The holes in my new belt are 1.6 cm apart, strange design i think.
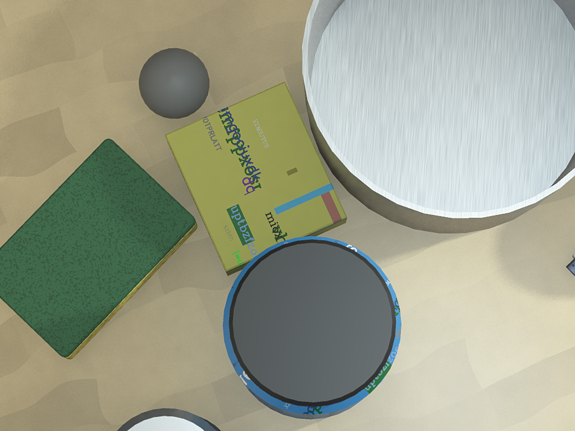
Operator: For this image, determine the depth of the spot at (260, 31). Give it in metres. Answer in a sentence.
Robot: It's 1.15 m away.
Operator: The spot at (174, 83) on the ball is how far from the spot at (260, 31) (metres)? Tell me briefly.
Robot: Close to 0.072 m.
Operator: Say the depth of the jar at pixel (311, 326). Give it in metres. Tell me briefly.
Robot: Roughly 0.978 m.
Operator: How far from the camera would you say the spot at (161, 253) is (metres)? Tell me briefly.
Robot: About 1.105 m.
